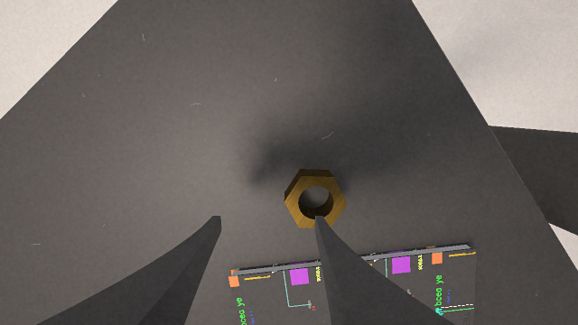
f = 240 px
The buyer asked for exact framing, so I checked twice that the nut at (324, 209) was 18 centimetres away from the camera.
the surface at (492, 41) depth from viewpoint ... 94 centimetres
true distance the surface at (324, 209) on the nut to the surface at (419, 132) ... 9 centimetres
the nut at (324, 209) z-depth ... 18 centimetres
